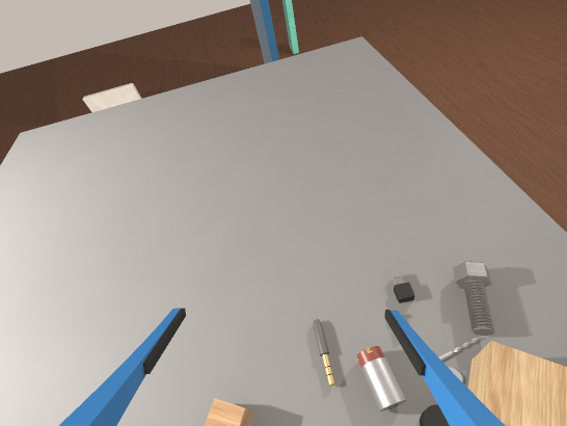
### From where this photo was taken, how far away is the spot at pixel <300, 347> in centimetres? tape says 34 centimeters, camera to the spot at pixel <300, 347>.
34 centimeters

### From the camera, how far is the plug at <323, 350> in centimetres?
32.4 centimeters

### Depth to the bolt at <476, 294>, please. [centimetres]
31.7 centimeters

